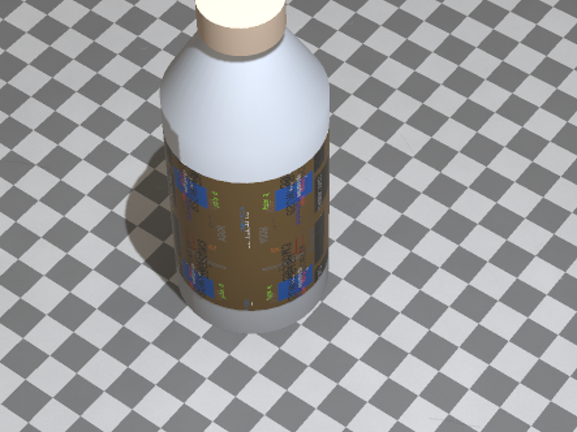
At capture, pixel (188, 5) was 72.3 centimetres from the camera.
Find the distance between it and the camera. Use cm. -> 72.3 cm
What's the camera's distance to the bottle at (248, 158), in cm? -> 55.4 cm
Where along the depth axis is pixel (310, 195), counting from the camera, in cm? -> 58.3 cm
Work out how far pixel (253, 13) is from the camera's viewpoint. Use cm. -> 53.4 cm
